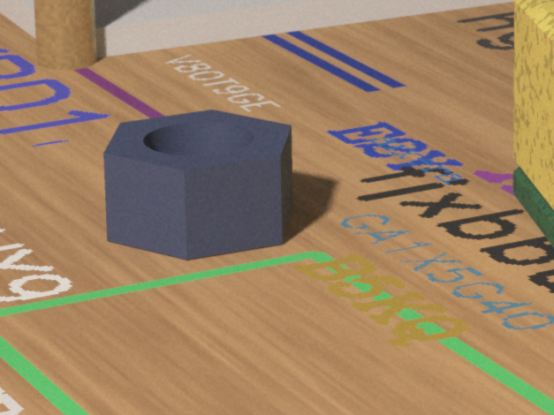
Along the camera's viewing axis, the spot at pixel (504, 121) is 23 inches out.
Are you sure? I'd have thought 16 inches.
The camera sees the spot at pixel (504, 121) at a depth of 23 inches.
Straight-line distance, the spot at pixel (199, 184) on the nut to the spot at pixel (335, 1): 6 inches.
